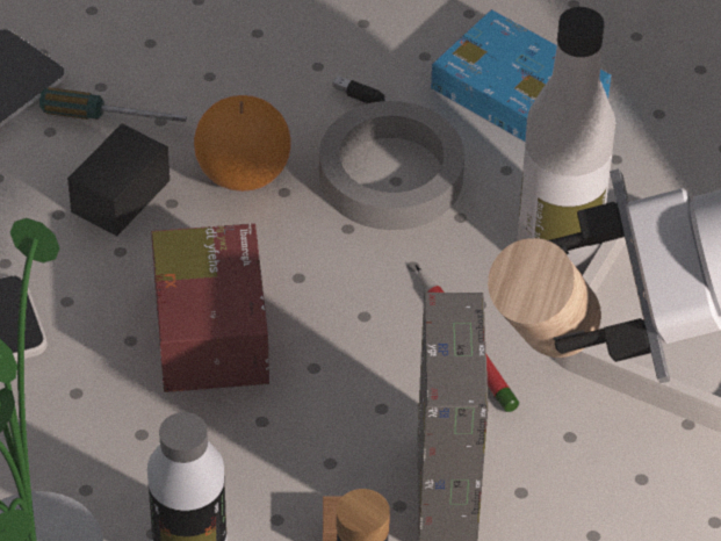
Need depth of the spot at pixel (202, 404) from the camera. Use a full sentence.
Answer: The distance from the camera to the spot at pixel (202, 404) is 1.91 metres.
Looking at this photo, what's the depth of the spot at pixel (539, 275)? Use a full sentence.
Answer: The z-distance from the camera to the spot at pixel (539, 275) is 1.54 metres.
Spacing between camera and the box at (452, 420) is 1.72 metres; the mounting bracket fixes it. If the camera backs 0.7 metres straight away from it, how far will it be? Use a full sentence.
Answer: Going by the figure you gave, it's 2.42 metres.
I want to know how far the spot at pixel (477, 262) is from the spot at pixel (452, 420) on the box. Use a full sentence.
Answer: A straight line from the spot at pixel (452, 420) on the box to the spot at pixel (477, 262) would be 0.29 metres long.
